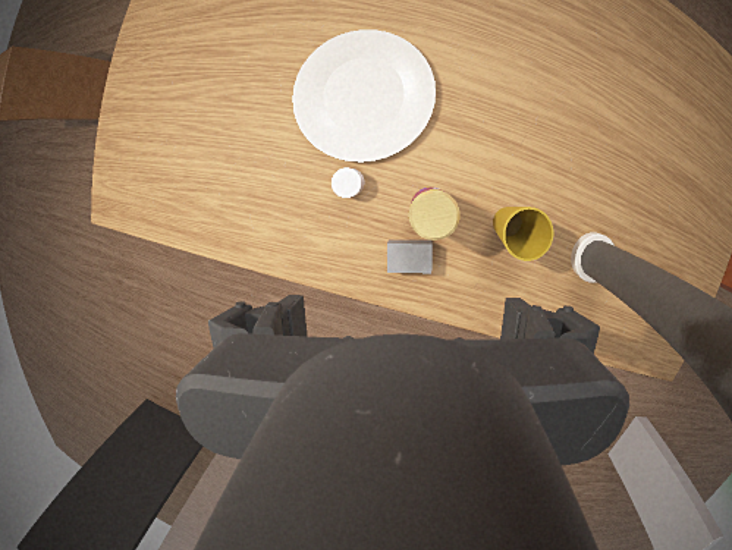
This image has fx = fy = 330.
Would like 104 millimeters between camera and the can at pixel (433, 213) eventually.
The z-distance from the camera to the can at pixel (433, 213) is 405 millimeters.
